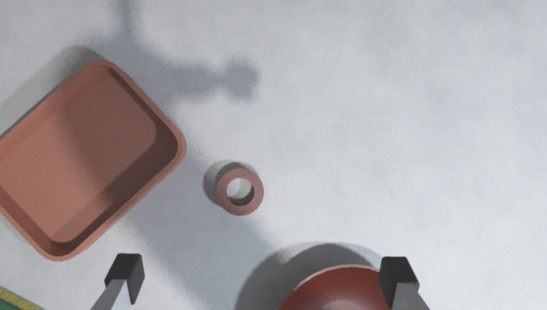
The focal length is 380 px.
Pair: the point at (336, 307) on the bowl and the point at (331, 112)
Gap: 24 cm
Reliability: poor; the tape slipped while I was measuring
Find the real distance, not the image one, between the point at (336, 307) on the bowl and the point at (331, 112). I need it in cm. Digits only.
23.2
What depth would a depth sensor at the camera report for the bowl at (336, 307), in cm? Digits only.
45.9
